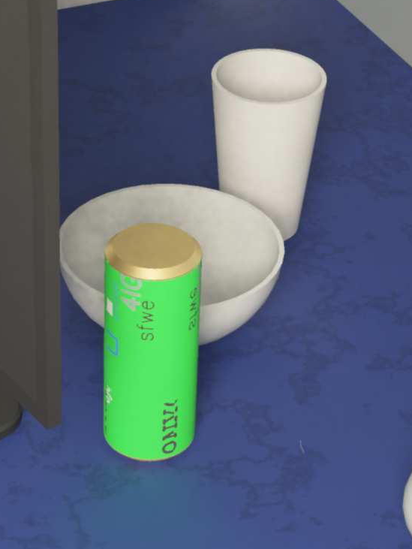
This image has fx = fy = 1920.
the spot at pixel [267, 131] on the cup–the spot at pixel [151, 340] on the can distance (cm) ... 23.3
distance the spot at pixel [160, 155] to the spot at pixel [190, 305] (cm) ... 34.9
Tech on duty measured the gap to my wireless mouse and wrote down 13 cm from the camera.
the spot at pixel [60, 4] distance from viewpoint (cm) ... 157.6
